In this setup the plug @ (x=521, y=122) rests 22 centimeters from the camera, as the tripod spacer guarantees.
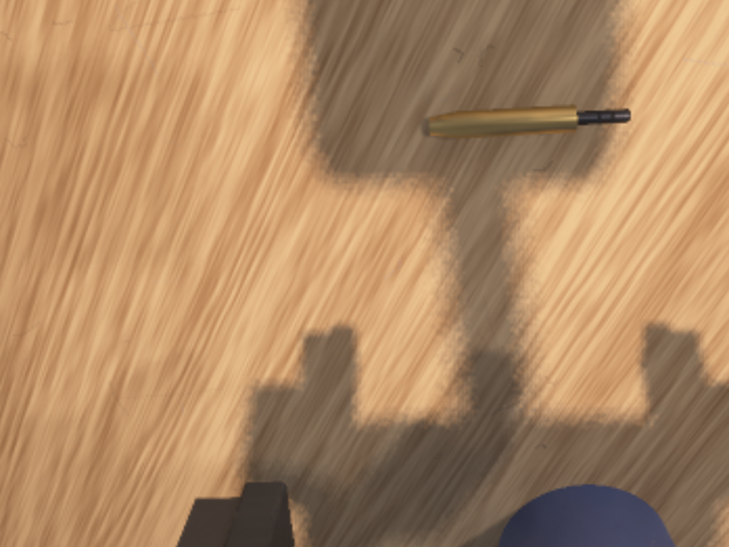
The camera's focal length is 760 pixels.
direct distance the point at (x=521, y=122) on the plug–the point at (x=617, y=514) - 15 centimeters
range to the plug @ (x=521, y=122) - 22 centimeters
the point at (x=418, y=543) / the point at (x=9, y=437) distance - 16 centimeters
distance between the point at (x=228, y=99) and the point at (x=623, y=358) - 16 centimeters
